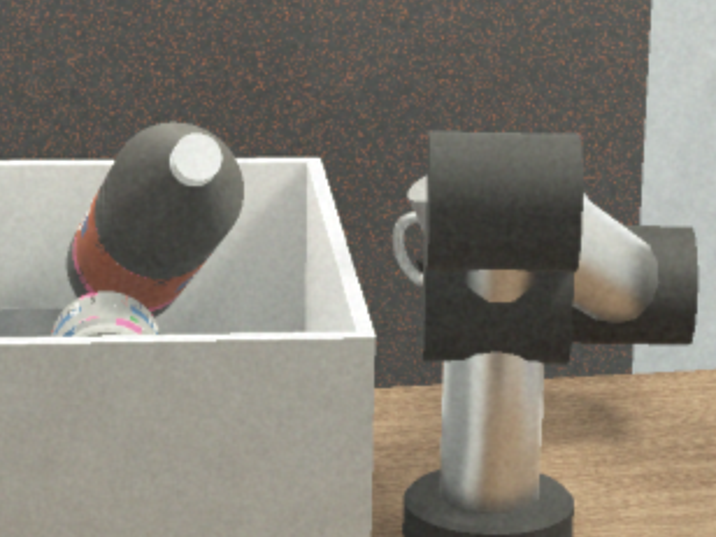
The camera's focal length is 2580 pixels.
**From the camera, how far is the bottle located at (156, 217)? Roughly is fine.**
1.6 m.

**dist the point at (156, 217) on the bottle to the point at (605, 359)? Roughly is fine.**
0.9 m.

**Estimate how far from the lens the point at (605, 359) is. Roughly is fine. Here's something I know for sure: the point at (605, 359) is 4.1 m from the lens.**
4.1 m.

